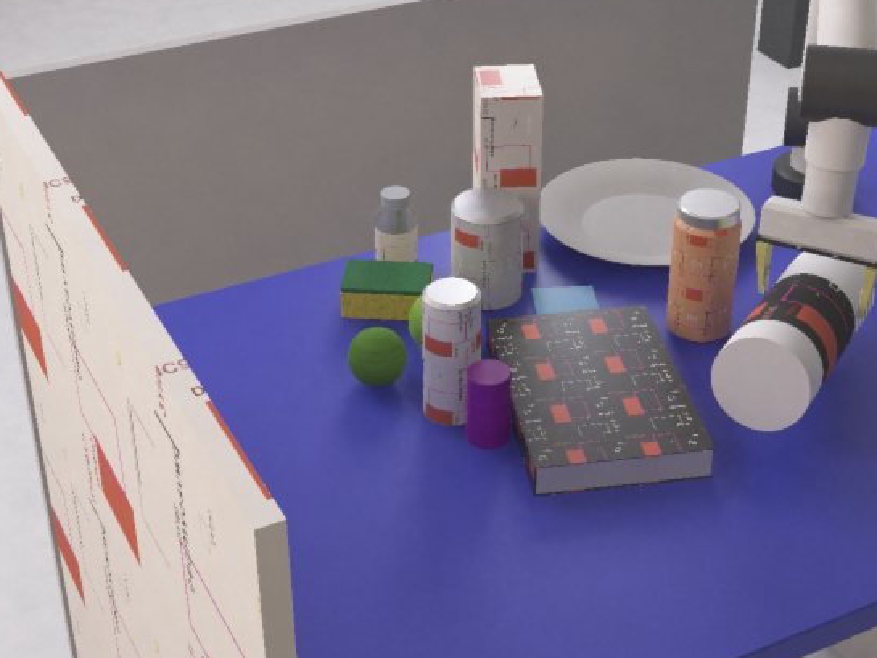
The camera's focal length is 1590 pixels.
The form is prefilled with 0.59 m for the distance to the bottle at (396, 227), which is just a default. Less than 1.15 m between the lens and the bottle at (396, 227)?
nope
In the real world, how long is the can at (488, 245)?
0.13 m
